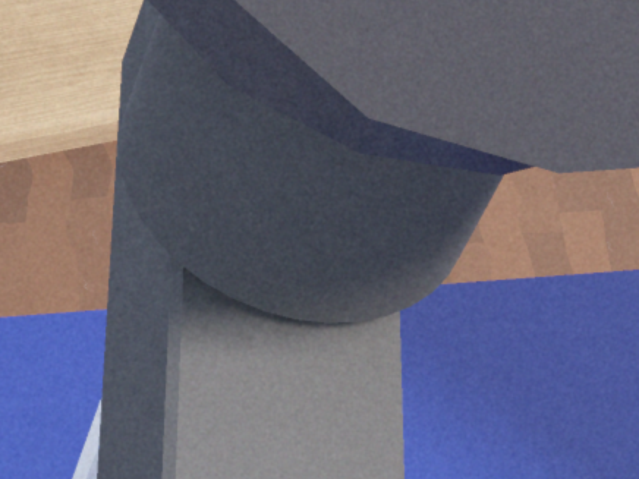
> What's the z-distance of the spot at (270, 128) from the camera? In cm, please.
32.2 cm
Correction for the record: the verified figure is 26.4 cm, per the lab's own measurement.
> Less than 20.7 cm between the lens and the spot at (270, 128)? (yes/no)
no
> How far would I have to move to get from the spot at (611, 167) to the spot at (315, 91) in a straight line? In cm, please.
3.3 cm
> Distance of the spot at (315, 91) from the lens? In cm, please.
24.4 cm
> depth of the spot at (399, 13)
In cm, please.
20.9 cm
